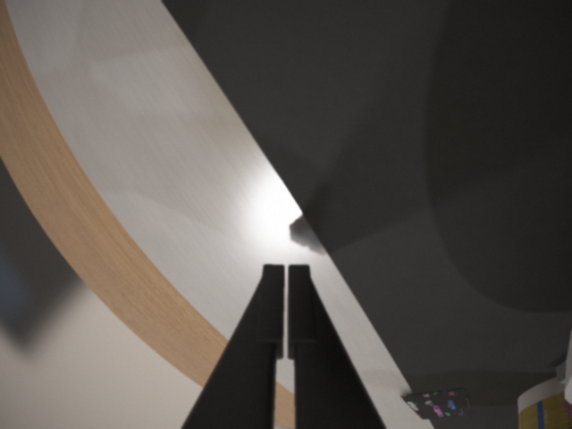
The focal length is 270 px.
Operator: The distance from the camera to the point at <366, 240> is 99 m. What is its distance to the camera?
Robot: That 99 m doesn't fit this picture. I'd estimate 99 mm.
